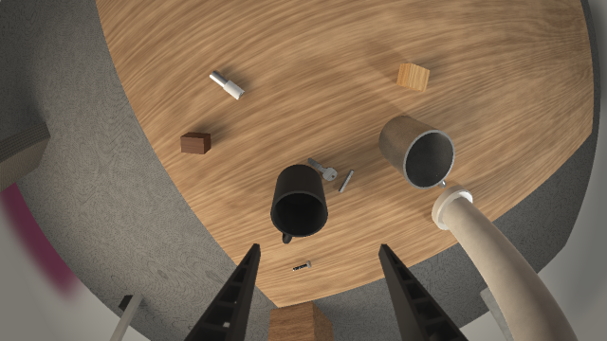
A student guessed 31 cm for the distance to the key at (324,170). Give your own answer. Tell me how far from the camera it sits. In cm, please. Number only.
31.1
